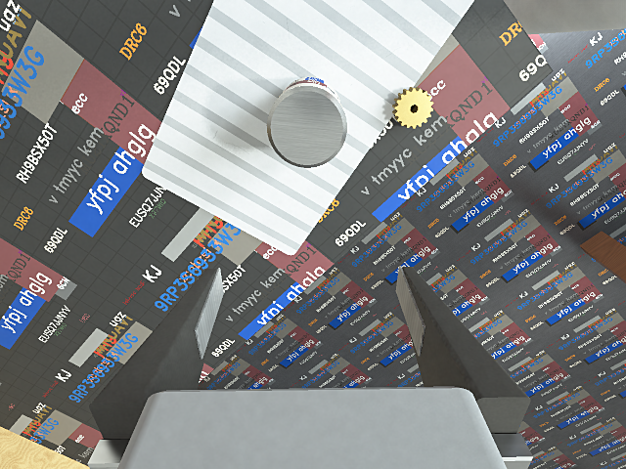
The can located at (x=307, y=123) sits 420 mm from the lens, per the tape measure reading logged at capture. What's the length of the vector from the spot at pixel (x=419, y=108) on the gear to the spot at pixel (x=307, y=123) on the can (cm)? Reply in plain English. I get 19.6 cm.
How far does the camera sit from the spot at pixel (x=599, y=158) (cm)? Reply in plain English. The depth is 174.6 cm.
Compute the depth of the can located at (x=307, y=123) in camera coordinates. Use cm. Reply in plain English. It's 42 cm.
